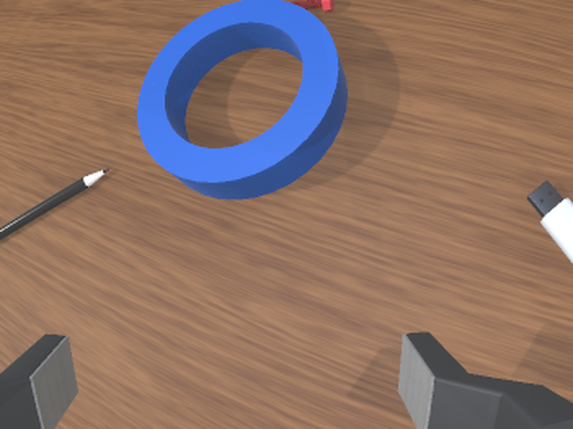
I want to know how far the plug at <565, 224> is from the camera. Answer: 181 millimeters
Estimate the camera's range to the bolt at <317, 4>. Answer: 259 millimeters
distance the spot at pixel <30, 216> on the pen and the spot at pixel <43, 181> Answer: 27 millimeters
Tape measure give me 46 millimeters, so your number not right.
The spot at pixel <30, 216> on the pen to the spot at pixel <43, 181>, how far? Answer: 46 millimeters
